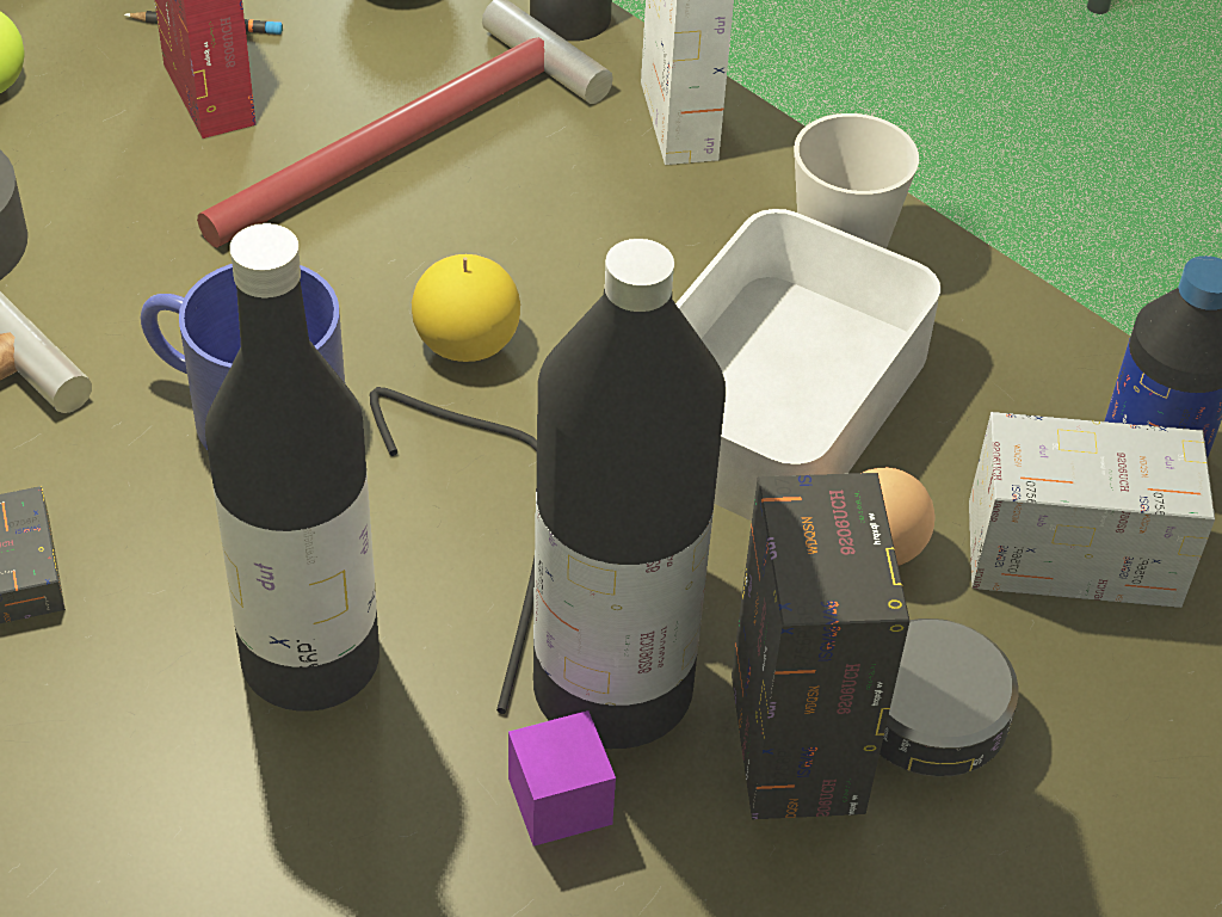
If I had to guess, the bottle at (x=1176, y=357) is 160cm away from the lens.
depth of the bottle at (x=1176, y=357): 119cm
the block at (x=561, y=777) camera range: 107cm
